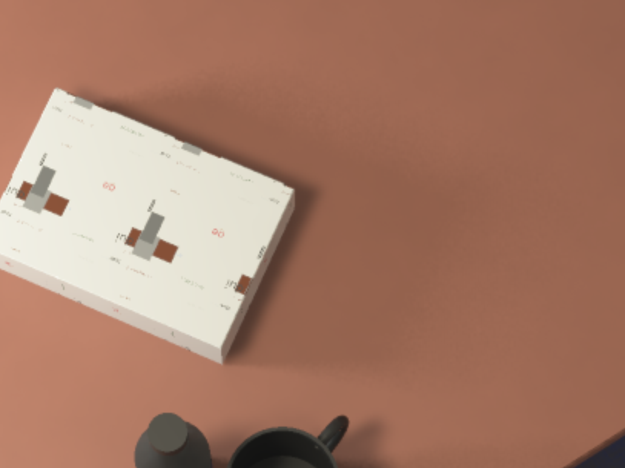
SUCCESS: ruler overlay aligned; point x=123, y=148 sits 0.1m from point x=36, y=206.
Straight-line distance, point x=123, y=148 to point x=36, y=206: 0.1m.
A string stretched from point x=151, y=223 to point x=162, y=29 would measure 0.2m.
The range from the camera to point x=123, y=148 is 2.5m.
